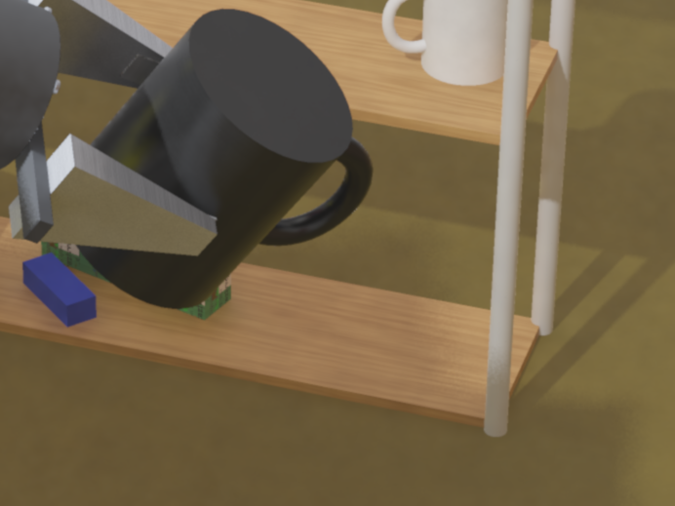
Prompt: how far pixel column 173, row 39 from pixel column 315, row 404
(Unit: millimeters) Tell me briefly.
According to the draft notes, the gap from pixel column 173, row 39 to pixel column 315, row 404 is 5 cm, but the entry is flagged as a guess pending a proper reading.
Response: Just about 339 mm.

